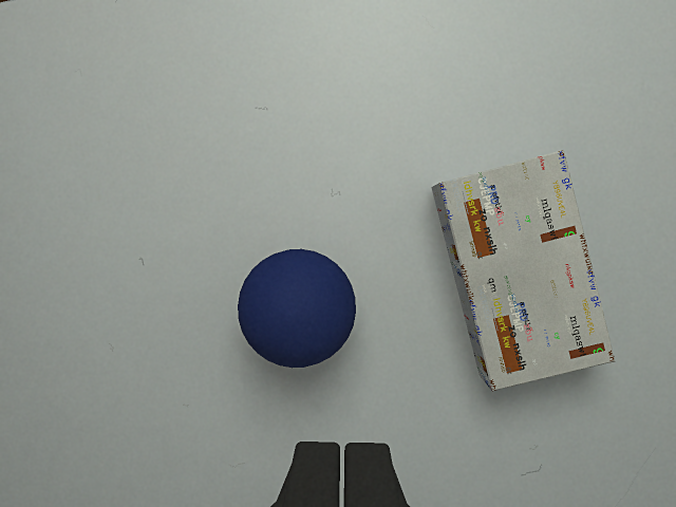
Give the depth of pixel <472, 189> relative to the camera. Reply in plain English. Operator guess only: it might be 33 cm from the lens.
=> Around 24.5 cm.
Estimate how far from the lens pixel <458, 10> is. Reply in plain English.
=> Maybe 26.9 cm.
